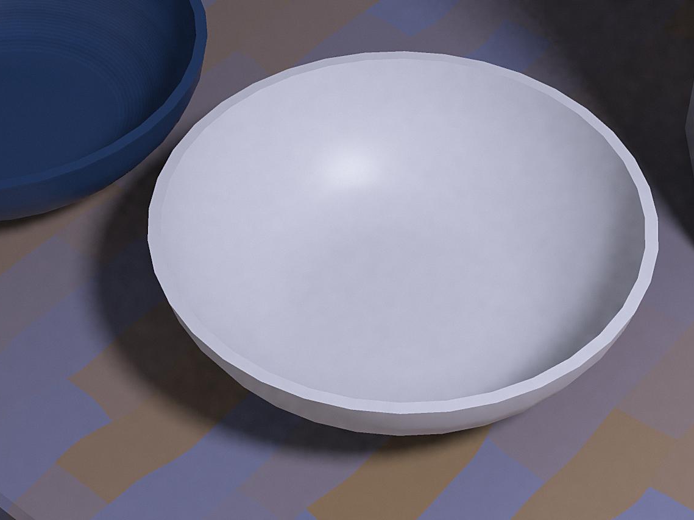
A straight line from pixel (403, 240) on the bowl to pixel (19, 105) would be 118 millimetres long.
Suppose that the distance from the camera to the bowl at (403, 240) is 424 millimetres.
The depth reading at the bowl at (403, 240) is 424 millimetres.
